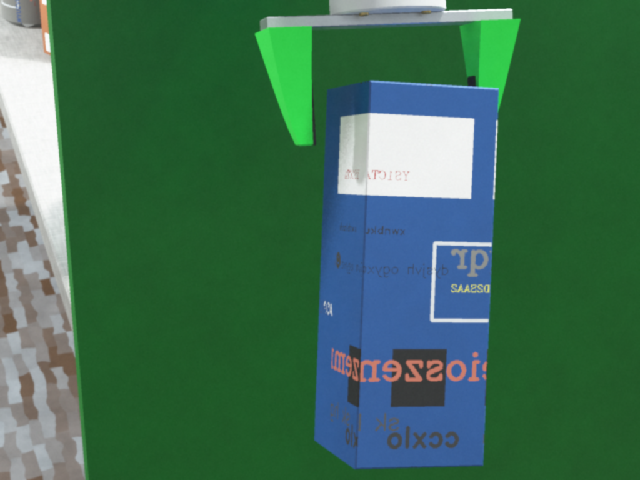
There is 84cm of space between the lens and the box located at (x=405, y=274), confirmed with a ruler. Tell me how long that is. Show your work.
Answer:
Distance from the camera ≈ 84.0 cm, as given
Edges: (399, 467), (413, 83)
Size in pixels = sqrt((413 - 399)^2 + (467 - 83)^2) = 384 px
Focal length ≈ 1320 px
True size = distance from the camera * size in pixels / focal length = 84.0 * 384 / 1320 = 24.4 cm
